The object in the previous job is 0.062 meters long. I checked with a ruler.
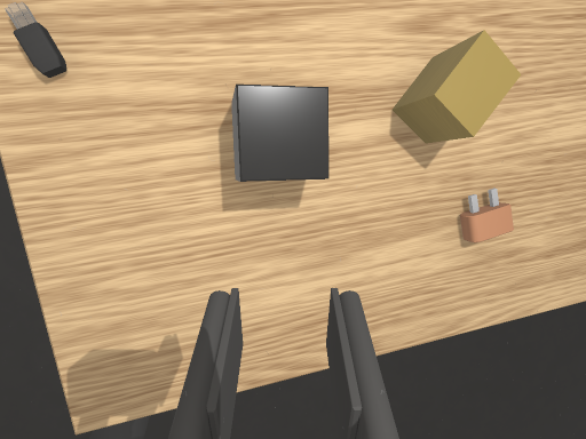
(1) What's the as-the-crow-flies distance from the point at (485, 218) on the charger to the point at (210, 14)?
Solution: Around 0.285 meters.
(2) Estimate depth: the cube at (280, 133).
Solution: Around 0.214 meters.
